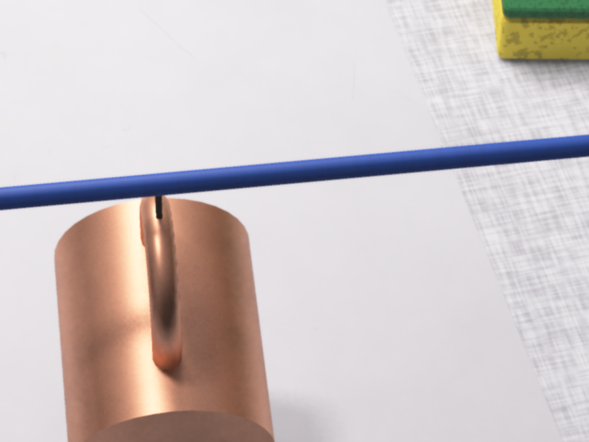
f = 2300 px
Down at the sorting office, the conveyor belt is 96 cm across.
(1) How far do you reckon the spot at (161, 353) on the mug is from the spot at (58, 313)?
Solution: 6.8 cm
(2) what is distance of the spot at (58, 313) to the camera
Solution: 79.7 cm
